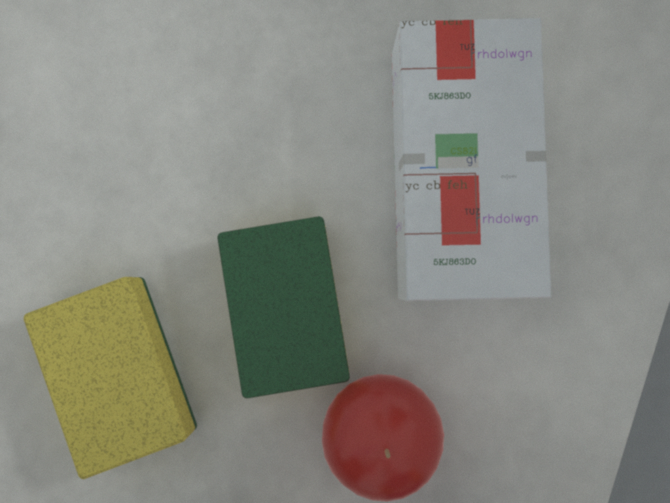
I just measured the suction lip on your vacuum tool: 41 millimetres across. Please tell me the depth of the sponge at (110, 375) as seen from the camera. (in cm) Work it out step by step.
Real size ≈ 11.0 cm
Opposite edges: (81, 293), (140, 458)
Size in the image = √((140 − 81)² + (458 − 293)²) = 175 px
Focal length ≈ 640 px
Depth = focal length × real size / size in the image = 640 × 11.0 / 175 = 40.2 cm
